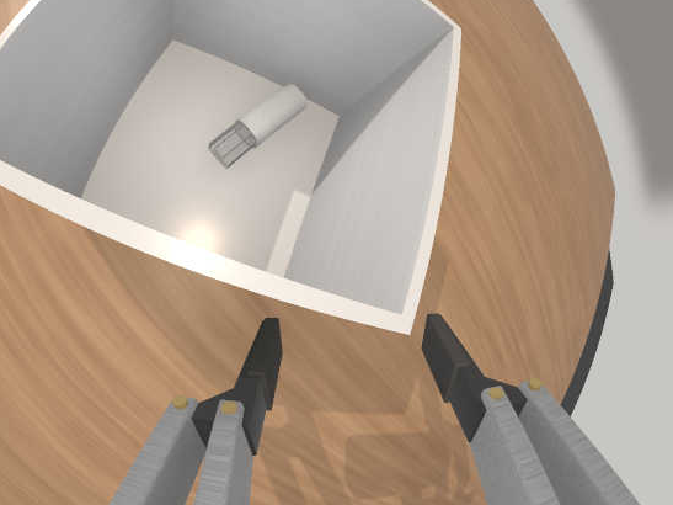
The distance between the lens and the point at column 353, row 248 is 8cm.
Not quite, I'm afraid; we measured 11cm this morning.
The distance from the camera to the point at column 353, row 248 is 11cm.
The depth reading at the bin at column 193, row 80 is 14.5cm.
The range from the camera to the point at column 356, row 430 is 19.7cm.
